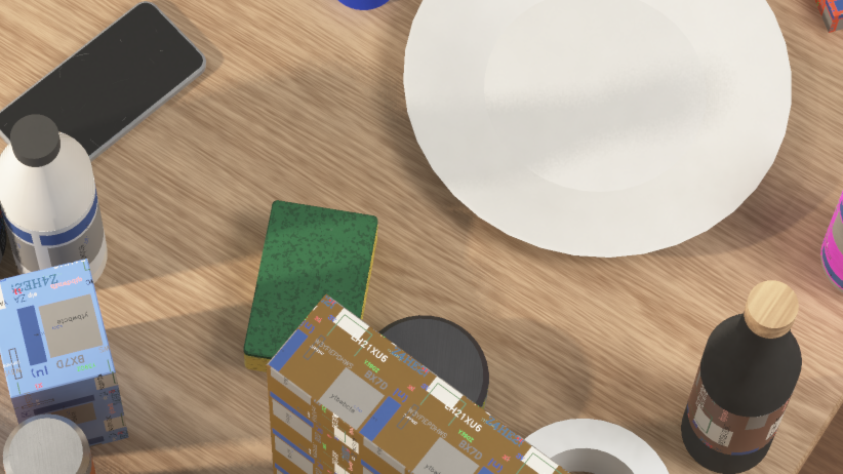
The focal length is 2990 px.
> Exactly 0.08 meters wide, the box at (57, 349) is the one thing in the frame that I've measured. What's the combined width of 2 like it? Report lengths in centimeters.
16 cm
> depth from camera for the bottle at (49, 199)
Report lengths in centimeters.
around 228 cm
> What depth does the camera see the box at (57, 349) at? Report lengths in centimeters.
around 226 cm
